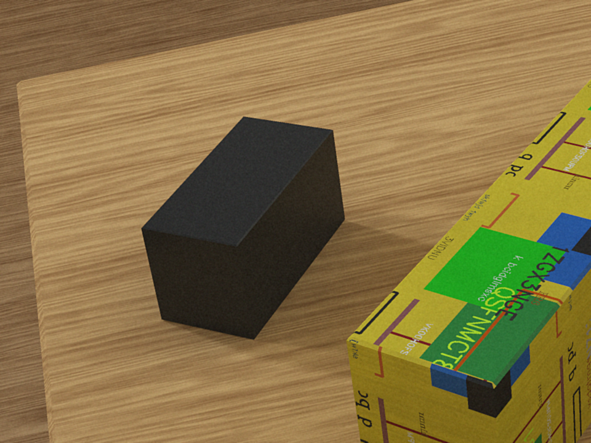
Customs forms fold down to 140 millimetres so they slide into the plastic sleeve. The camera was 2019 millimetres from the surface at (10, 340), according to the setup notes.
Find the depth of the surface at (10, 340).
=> 2019 millimetres
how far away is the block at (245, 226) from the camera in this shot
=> 425 millimetres
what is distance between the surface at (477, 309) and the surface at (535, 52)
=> 211 millimetres
